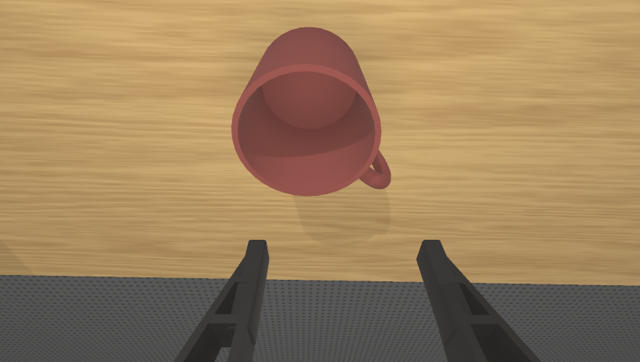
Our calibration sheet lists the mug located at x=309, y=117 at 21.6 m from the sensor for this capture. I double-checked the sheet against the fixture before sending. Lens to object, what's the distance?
About 21.6 centimetres, going by the photo. Is 21.6 m a typo?
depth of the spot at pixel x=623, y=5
around 17.6 centimetres
